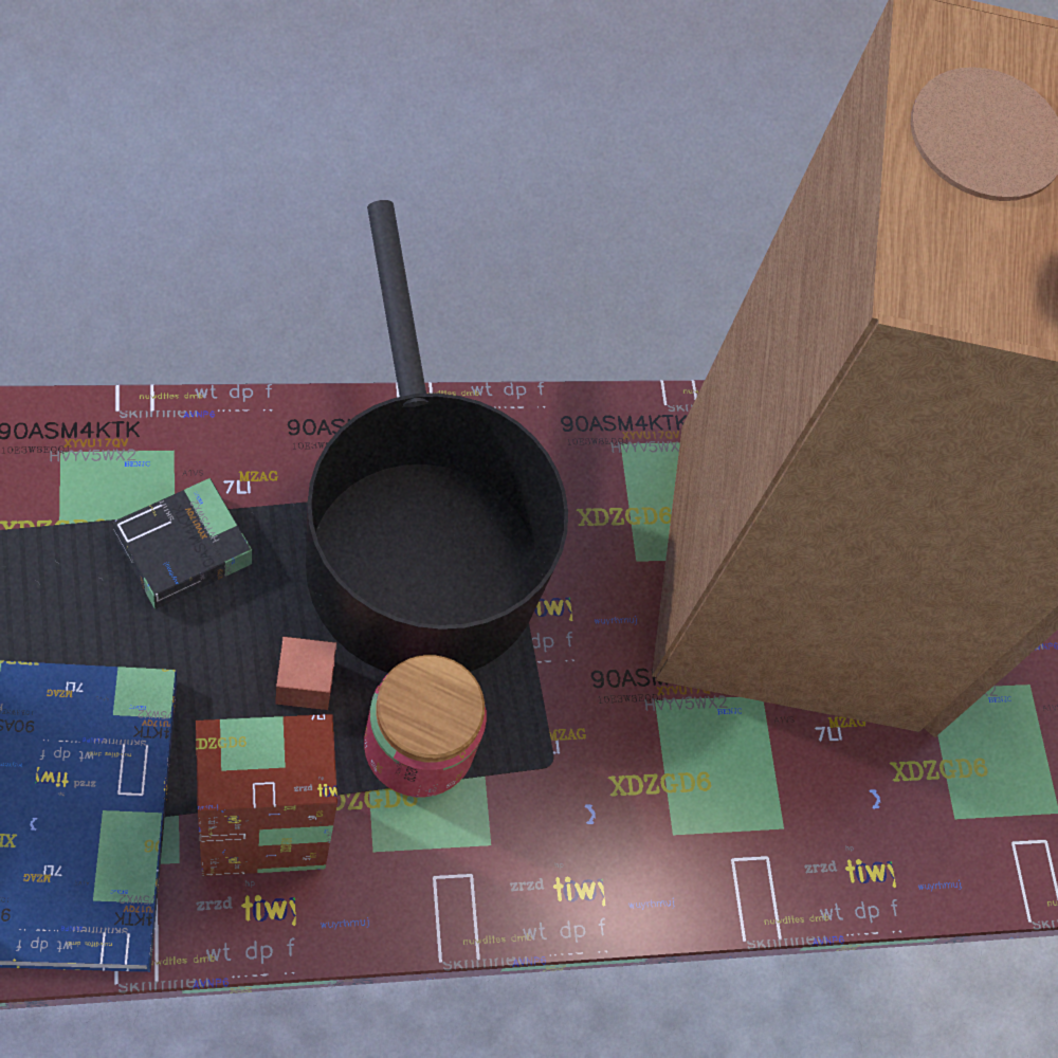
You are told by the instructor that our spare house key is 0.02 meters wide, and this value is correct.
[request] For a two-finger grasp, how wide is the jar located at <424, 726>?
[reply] 0.09 meters.
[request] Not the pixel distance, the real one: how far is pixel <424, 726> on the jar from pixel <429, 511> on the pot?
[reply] 0.24 meters.
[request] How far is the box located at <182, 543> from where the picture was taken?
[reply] 1.37 meters.
